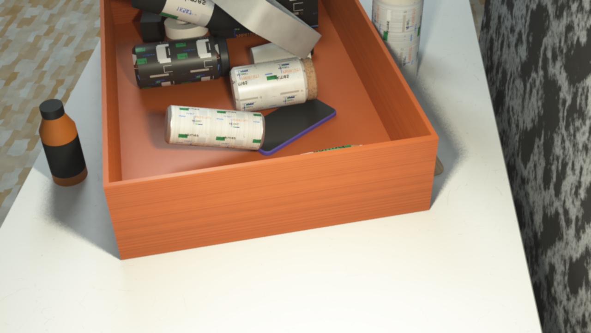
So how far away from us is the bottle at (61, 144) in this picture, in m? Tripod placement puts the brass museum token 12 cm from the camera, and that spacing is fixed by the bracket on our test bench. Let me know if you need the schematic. About 0.991 meters.
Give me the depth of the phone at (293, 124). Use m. About 1.114 meters.
